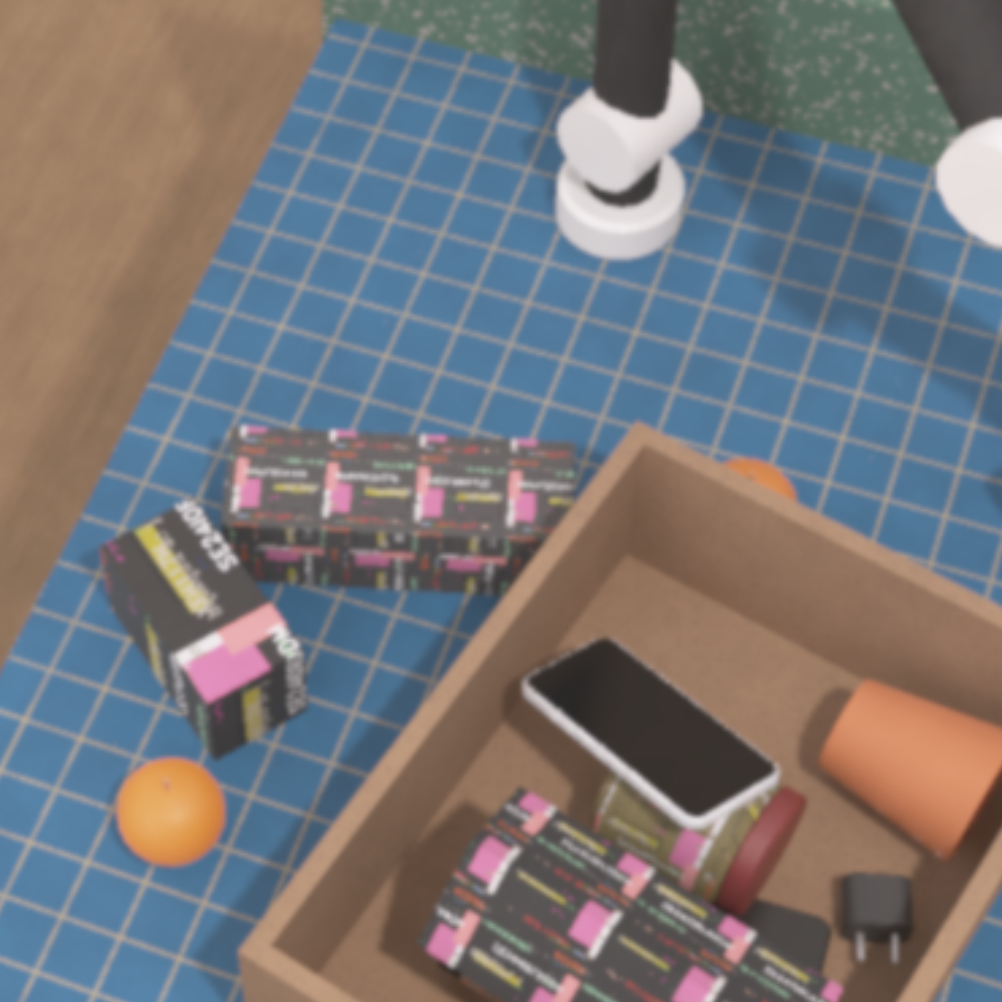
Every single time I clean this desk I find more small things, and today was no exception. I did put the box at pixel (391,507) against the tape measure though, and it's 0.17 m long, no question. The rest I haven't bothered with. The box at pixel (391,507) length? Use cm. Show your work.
Actual size ≈ 17.0 cm (given)
No estimate is needed, so the answer is 17.0 cm.
